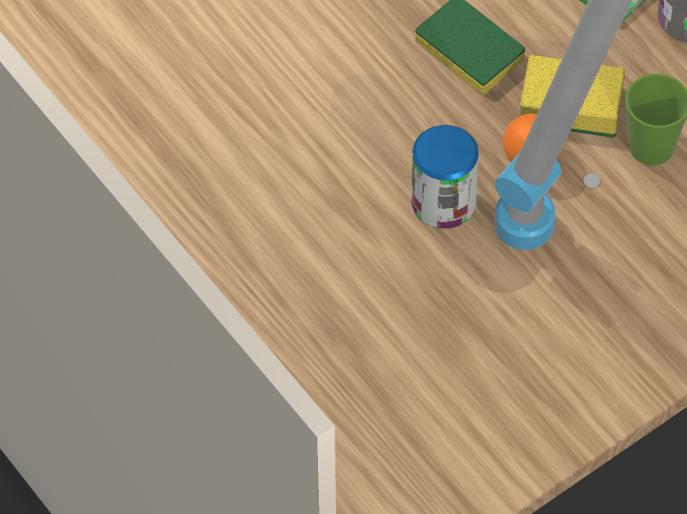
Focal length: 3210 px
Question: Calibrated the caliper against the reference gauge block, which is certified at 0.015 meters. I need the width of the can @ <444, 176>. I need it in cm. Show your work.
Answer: Depth ≈ 358.4 cm
Edge pixels: (412, 175), (477, 178)
Size in the image = sqrt((477 - 412)^2 + (178 - 175)^2) = 65 px
Real size = depth * size in the image / focal length = 358.4 * 65 / 3210 = 7.3 cm
